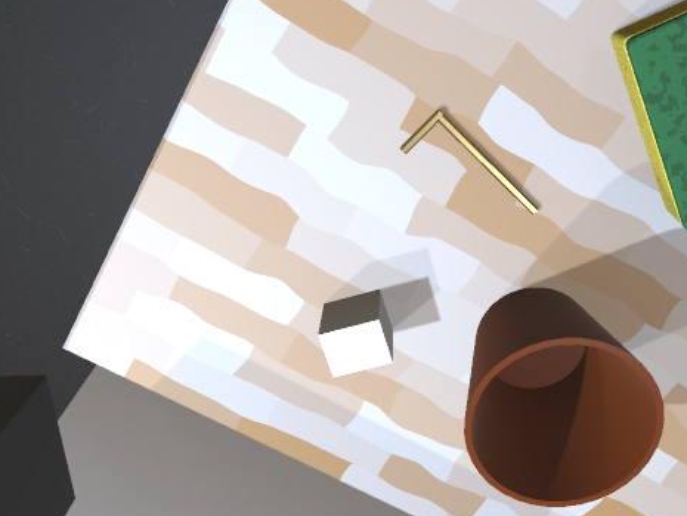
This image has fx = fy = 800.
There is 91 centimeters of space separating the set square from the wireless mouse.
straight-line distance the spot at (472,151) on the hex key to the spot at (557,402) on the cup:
13 centimeters
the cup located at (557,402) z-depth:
39 centimeters
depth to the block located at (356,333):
36 centimeters
